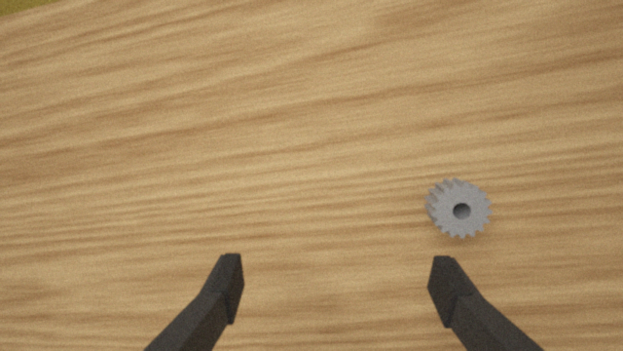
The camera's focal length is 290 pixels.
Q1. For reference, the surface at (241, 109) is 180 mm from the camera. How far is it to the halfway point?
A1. Going by the figure you gave, it's 90 mm.

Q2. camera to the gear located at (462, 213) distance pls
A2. That's 157 mm.

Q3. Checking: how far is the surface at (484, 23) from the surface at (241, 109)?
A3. It comes to 141 mm.

